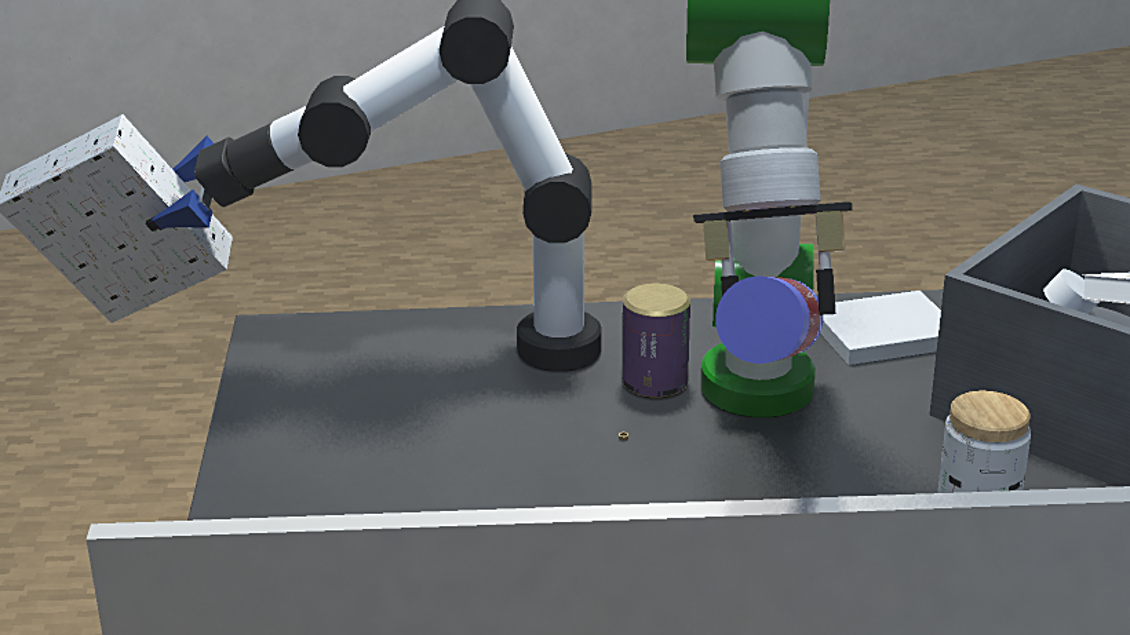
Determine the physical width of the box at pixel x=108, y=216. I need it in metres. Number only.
0.218
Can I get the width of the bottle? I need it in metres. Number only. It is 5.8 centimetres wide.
0.058
